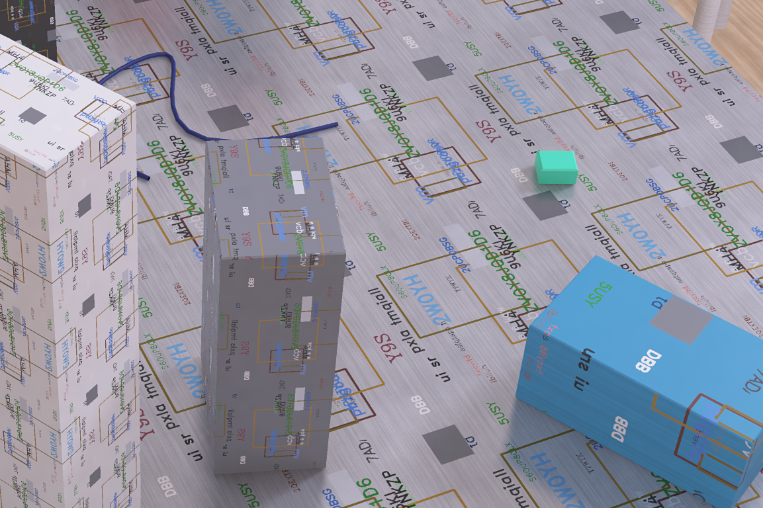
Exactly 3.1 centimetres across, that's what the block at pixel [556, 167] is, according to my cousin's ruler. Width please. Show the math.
Real size = 3.1 cm (your figure)
So the width is 3.1 cm.
